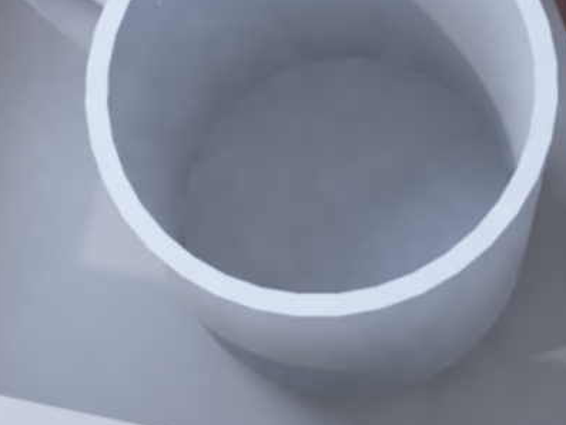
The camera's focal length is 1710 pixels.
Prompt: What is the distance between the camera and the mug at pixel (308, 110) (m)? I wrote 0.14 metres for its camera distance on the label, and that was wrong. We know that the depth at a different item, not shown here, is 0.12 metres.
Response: 0.31 metres

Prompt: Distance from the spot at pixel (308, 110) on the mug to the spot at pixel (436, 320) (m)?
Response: 0.07 metres

